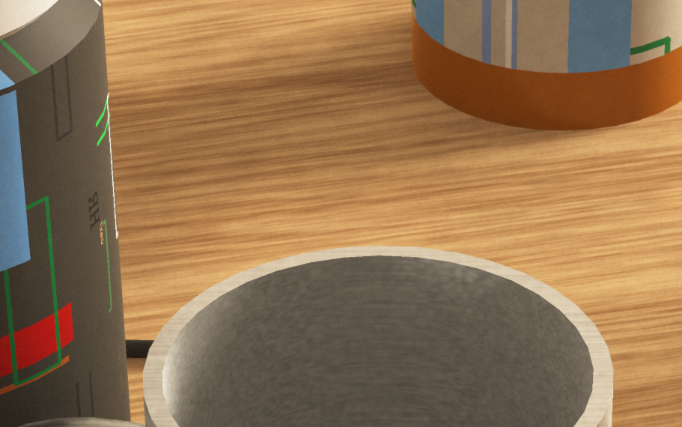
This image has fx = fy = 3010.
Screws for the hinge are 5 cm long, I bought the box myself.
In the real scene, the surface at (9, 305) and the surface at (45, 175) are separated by 2 cm, point to point.
